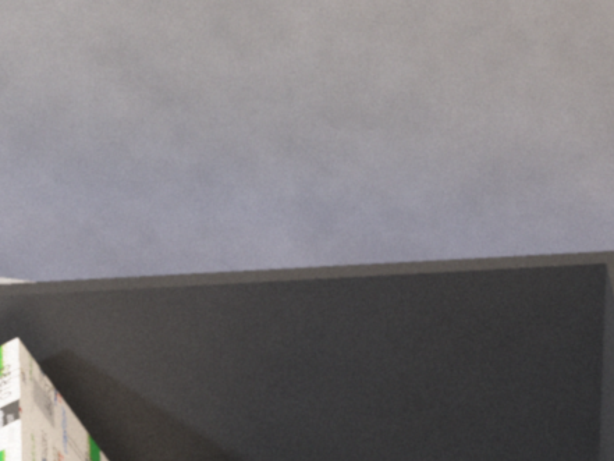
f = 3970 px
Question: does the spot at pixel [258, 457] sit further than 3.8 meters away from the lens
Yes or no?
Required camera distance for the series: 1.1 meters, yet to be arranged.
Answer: no

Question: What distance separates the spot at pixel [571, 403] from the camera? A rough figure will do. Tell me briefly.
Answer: The camera is 2.4 meters from the spot at pixel [571, 403].

